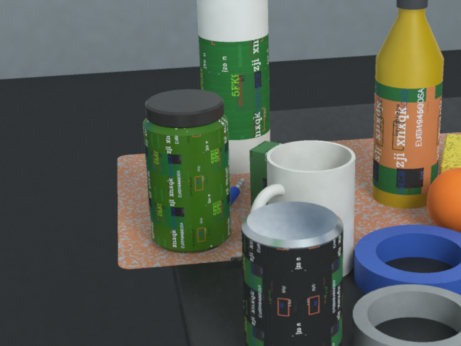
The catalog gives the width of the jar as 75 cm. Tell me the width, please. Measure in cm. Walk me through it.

75 cm can't be right, so I'll go by the picture.
Distance from the camera ~ 87.3 cm
Opposite edges: (146, 172), (229, 170)
Apparent size = sqrt((229 - 146)**2 + (172 - 170)**2) = 83 px
Focal length ~ 960 px
Real size = distance from the camera * apparent size / focal length = 87.3 * 83 / 960 = 7.5 cm
